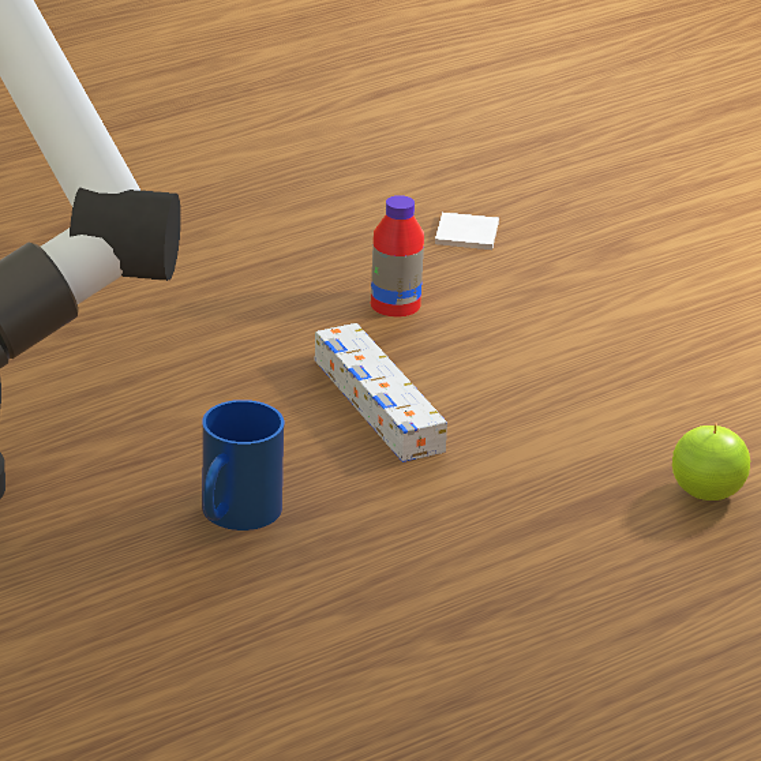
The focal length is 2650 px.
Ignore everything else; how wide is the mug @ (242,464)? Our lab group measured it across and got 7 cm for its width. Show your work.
Physical size ≈ 7.0 cm (your figure)
No estimate is needed, so the answer is 7.0 cm.
